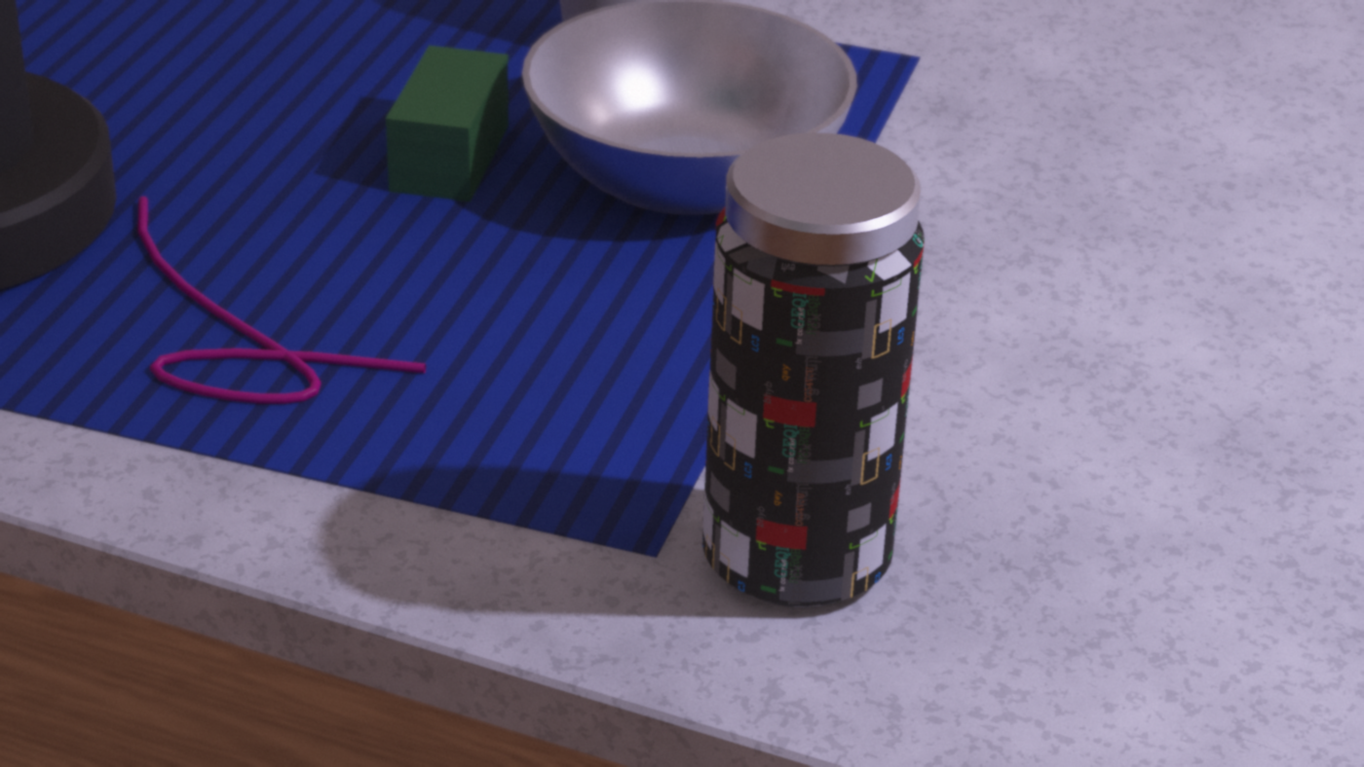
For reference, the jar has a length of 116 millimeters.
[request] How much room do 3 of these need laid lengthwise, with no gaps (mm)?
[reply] Going by the figure you gave, it's 348 millimeters.
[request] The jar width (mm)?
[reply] 47 millimeters wide.
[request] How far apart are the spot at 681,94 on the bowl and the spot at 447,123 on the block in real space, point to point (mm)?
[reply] I get 89 millimeters.
